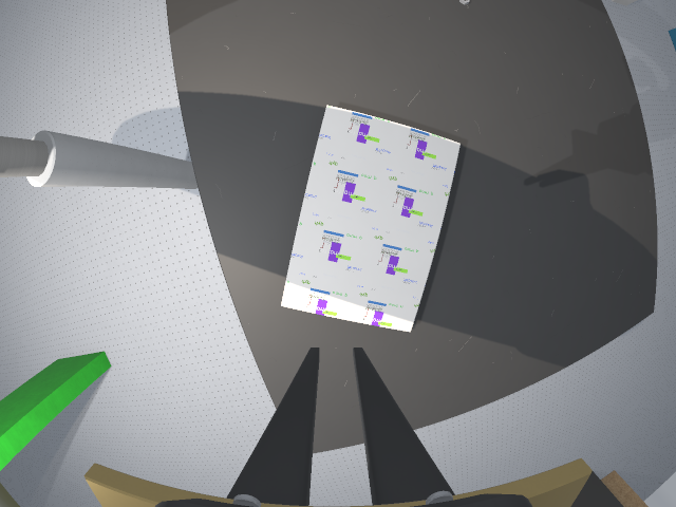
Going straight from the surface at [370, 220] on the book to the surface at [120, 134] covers 110.6 cm.
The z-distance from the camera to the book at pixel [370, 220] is 35.6 cm.
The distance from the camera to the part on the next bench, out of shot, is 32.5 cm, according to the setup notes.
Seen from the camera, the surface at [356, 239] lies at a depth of 35.9 cm.
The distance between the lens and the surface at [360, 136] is 33.9 cm.
